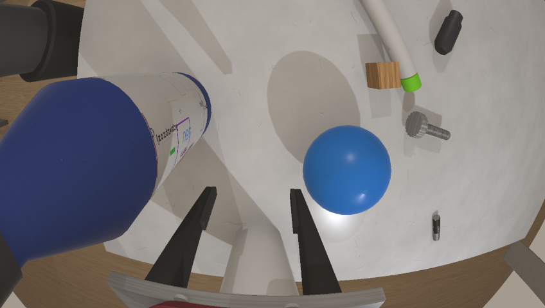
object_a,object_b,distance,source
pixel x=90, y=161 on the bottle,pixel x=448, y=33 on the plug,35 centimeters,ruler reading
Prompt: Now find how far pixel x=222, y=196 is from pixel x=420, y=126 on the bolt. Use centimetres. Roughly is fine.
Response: about 26 centimeters

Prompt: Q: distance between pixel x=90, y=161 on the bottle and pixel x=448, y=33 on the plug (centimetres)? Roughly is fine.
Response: 35 centimeters

